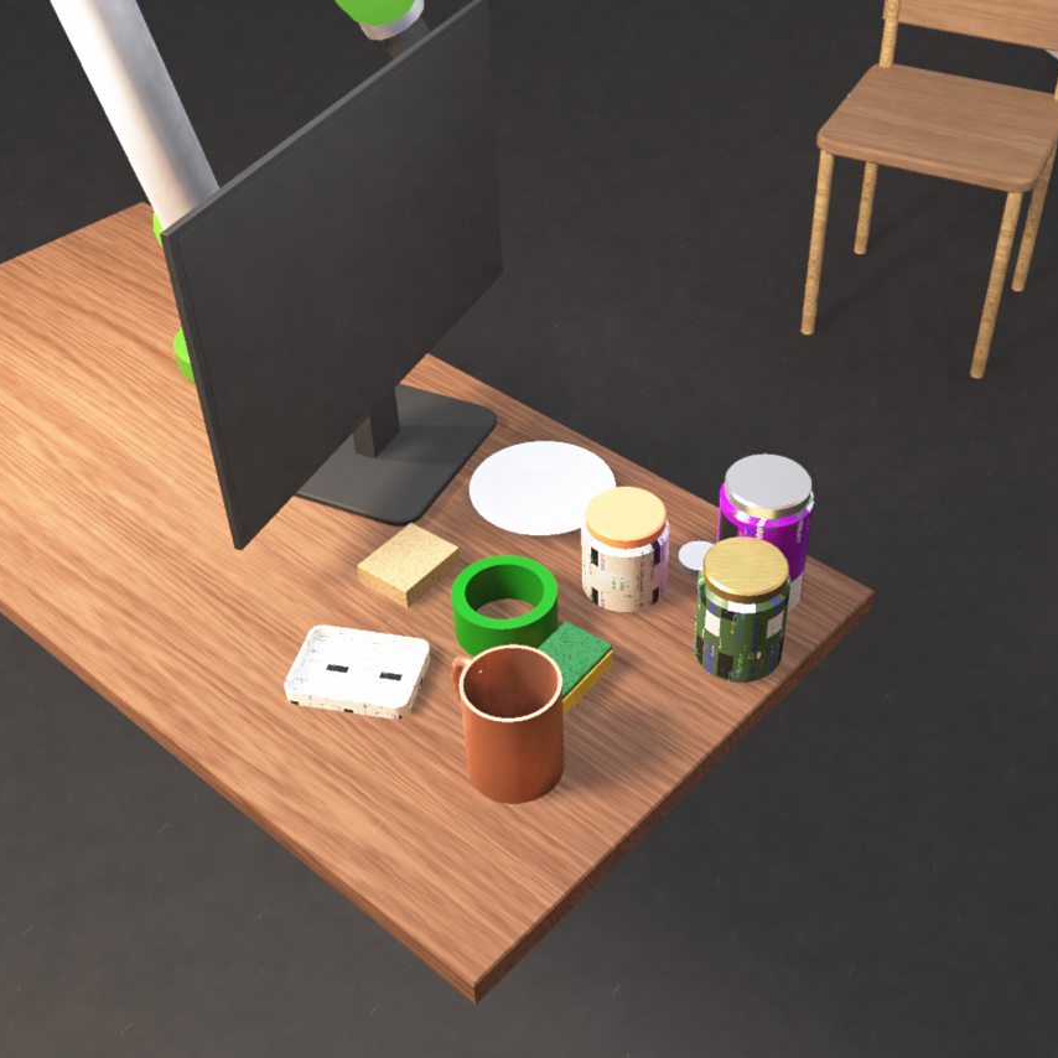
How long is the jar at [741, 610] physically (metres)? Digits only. 0.14
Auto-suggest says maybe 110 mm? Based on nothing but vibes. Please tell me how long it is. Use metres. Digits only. 0.14
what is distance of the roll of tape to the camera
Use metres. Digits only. 1.39
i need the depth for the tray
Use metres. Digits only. 1.32
